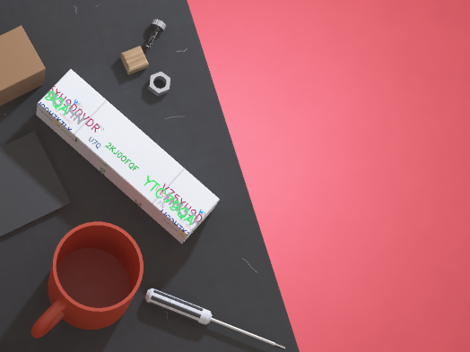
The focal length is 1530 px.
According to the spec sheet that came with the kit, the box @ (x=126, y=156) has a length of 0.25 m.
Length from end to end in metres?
0.25 m
